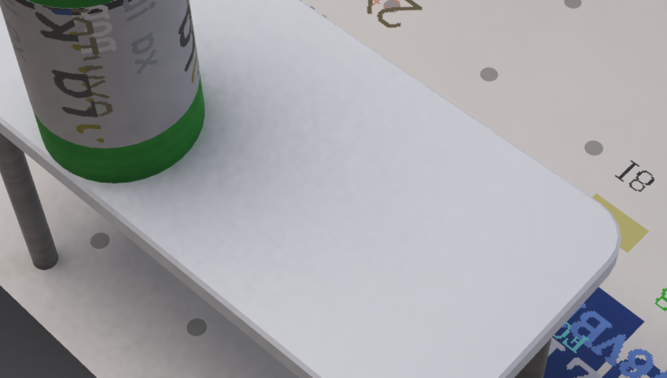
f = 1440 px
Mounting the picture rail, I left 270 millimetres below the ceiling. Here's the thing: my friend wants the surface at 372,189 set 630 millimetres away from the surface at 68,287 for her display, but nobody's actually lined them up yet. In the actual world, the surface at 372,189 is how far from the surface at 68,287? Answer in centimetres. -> Roughly 14 cm in a straight line.
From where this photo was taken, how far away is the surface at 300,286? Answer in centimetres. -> Roughly 34.4 cm from the viewpoint.
